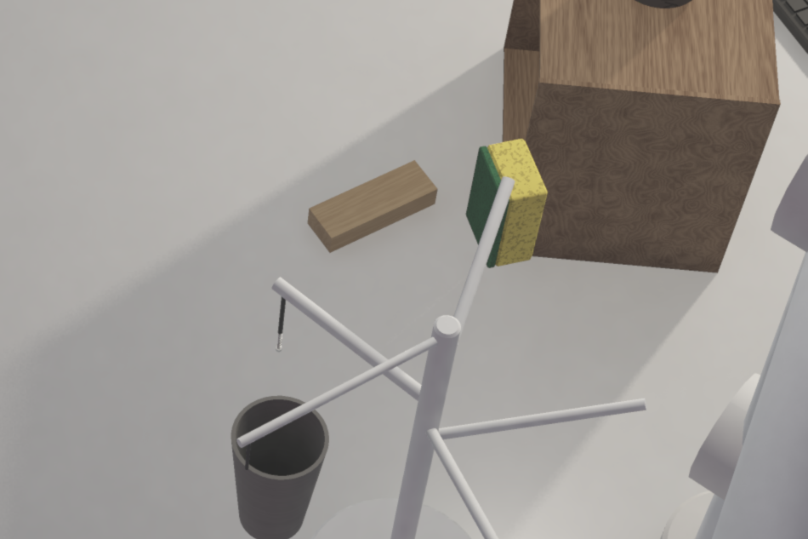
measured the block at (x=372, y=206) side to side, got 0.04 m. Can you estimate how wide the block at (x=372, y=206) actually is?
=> 0.04 m
